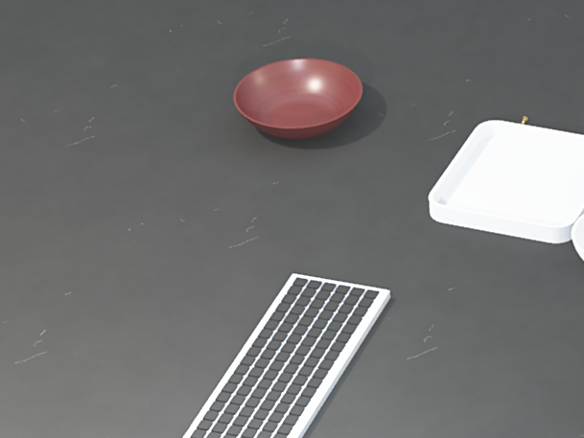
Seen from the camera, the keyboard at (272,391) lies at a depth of 4.64 metres.
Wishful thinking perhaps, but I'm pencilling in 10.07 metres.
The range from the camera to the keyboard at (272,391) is 4.64 metres.
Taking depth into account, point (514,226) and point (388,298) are 0.2 metres apart.
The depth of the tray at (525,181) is 5 metres.
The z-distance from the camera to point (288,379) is 4.66 metres.
